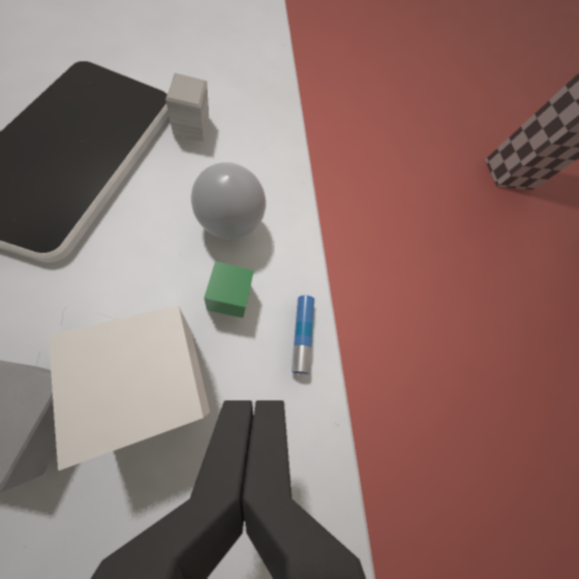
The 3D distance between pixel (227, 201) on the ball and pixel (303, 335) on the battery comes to 3.2 inches.
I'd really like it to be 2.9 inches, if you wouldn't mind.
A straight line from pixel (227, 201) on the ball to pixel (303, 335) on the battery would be 3.2 inches long.
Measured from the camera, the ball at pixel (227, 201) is 5.5 inches away.
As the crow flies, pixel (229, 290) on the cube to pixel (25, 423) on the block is 3.6 inches.
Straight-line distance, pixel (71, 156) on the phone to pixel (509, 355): 47.4 inches.
